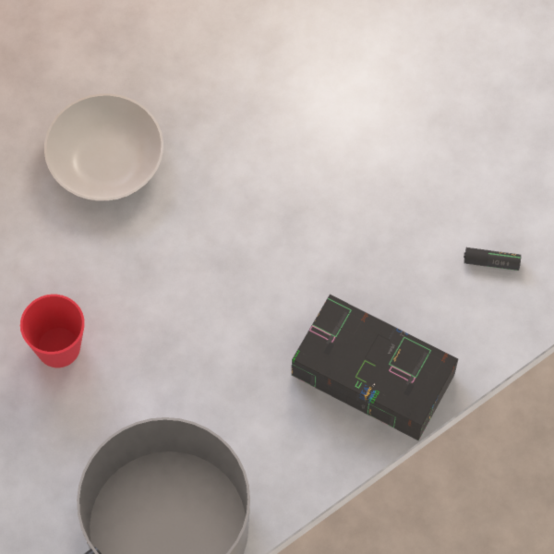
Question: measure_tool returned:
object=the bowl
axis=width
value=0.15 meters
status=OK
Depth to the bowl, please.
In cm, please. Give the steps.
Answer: True size = 15.0 cm (given)
Endpoints: (44, 147), (162, 147)
Size in the image = 162 − 44 = 118 px
Focal length ≈ 2100 px
Depth = focal length × true size / size in the image = 2100 × 15.0 / 118 = 266.9 cm
